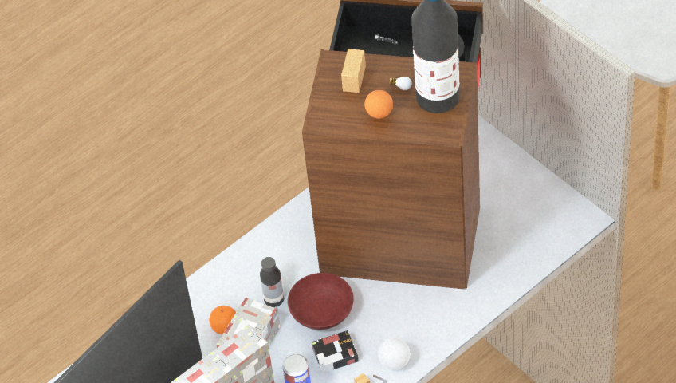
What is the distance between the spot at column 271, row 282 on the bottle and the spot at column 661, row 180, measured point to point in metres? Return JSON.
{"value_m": 1.69}
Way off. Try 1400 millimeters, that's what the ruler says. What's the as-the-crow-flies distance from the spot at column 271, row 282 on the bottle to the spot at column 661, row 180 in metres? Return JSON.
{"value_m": 1.4}
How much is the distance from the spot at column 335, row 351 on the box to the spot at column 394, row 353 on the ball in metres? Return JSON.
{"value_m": 0.11}
